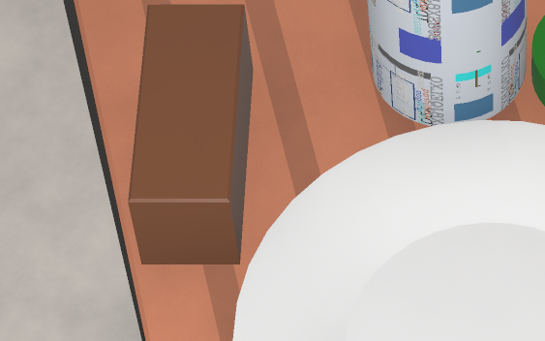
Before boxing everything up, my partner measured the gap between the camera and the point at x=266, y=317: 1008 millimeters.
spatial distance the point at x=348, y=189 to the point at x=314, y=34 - 97 millimeters
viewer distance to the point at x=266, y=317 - 1008 millimeters
